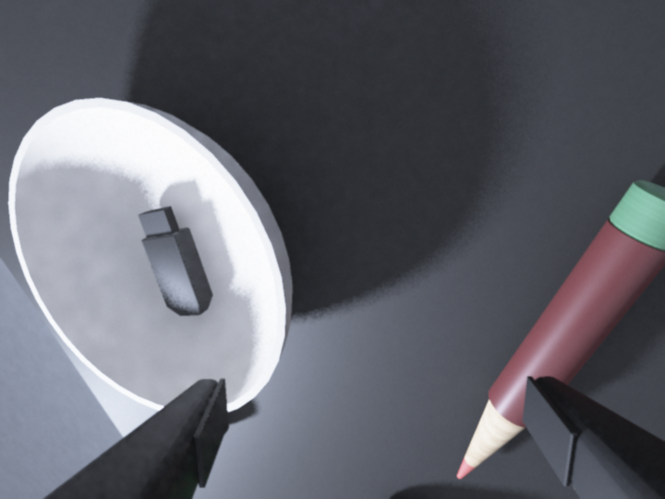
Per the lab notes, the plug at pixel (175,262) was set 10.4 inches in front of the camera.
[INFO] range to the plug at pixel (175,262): 10.4 inches.
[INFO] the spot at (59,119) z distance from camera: 8.6 inches.
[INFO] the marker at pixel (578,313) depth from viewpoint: 7.2 inches.
